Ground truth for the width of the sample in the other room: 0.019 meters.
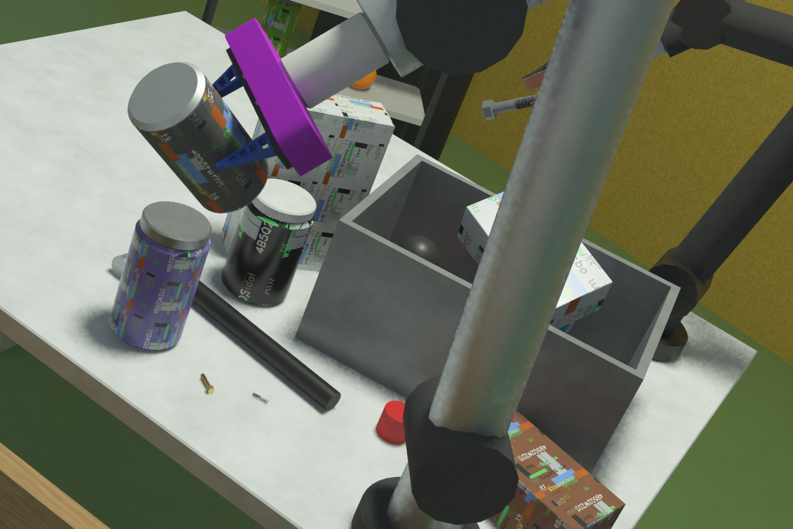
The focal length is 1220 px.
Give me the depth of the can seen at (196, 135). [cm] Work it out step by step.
Real size: about 6.4 cm
Endpoints: (167, 165), (230, 111)
Size in the image = sqrt((230 - 167)^2 + (165 - 111)^2) = 83 px
Depth = focal length * real size / size in the image = 1220 * 6.4 / 83 = 94.1 cm
